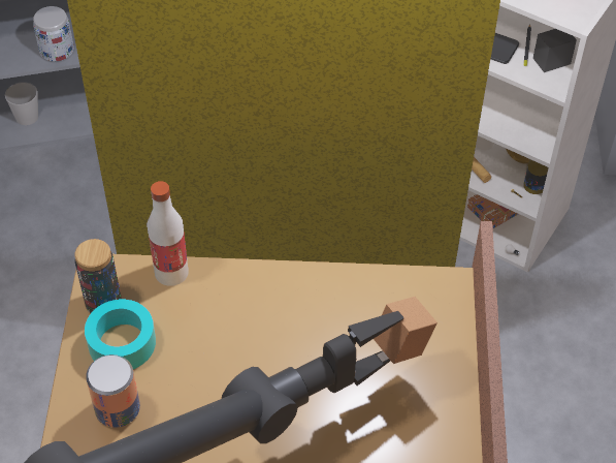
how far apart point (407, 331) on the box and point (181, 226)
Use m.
0.43
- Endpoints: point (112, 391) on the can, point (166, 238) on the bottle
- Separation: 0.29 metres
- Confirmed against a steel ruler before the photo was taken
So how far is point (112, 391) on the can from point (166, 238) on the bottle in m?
0.29
